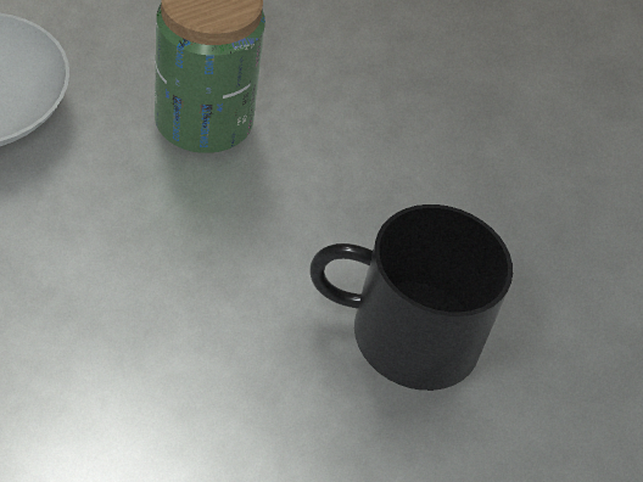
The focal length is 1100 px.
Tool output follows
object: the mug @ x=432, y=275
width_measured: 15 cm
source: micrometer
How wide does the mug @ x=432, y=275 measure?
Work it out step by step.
Real span = 15.0 cm, as given
No estimate is needed, so the answer is 15.0 cm.
